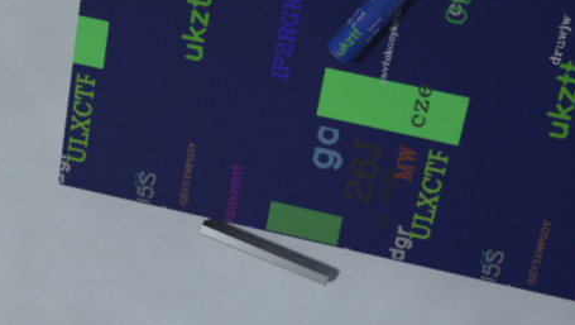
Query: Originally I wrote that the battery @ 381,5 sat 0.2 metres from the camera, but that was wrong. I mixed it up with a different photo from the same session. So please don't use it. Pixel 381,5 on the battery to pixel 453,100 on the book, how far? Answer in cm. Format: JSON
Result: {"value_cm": 4.2}
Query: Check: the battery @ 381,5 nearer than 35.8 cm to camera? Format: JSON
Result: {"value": true}
